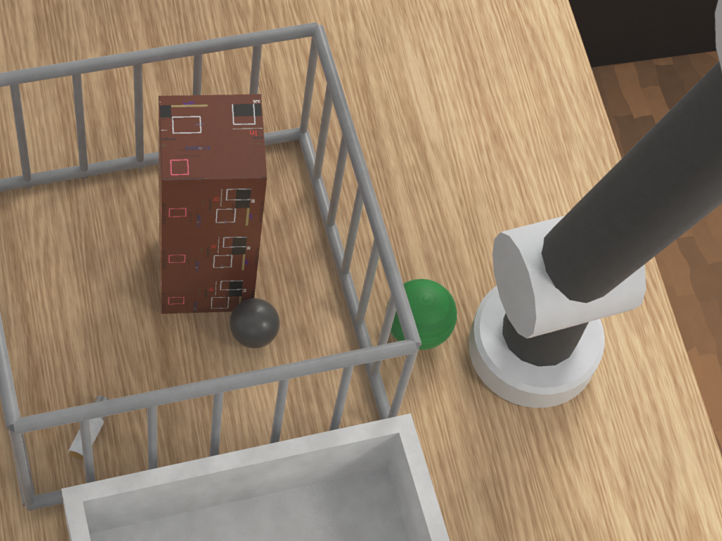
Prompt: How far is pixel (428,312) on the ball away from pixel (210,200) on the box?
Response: Estimated: 22cm.

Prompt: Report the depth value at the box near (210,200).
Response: Approximately 120cm.

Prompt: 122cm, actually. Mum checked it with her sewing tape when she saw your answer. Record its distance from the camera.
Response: No need to estimate: it's 122cm.

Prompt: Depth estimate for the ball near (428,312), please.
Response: The depth is 134cm.

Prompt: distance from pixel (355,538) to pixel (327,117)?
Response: 33cm

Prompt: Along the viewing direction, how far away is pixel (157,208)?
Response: That's 142cm.

